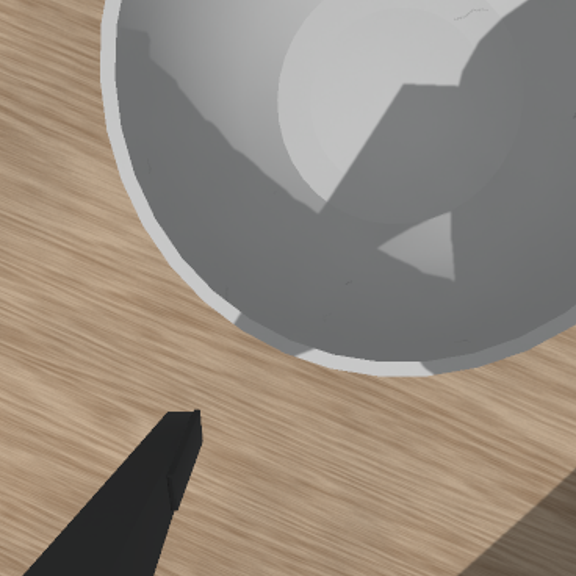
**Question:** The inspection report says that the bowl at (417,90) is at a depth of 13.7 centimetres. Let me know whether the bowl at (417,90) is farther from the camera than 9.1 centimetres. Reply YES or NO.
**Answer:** YES

